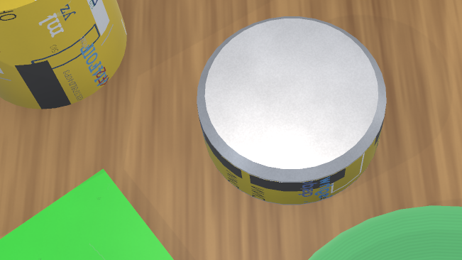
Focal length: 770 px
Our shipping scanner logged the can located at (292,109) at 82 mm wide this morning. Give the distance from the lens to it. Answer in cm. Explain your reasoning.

Actual size: about 8.2 cm (given)
Edges: (198, 110), (385, 110)
Size in pixels = 385 - 198 = 187 px
Distance = focal length * actual size / size in pixels = 770 * 8.2 / 187 = 33.8 cm
